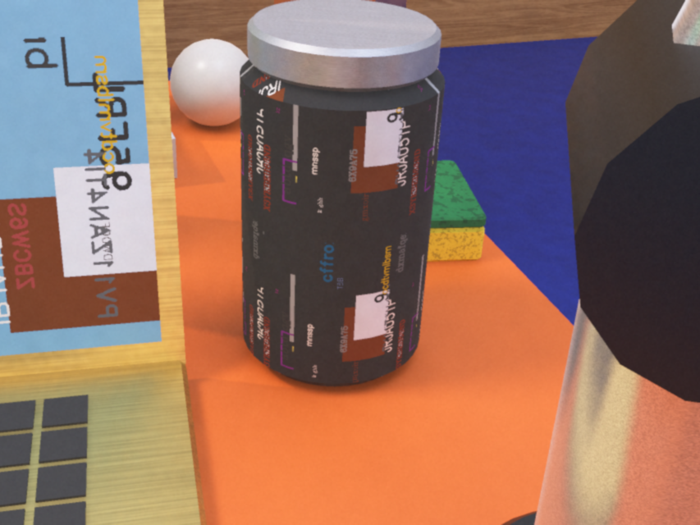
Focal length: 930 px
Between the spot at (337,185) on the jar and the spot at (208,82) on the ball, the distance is 28.6 cm.
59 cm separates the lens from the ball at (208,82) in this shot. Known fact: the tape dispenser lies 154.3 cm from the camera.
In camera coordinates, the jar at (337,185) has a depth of 33.2 cm.
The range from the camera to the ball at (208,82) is 59 cm.
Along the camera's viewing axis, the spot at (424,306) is 44.2 cm out.
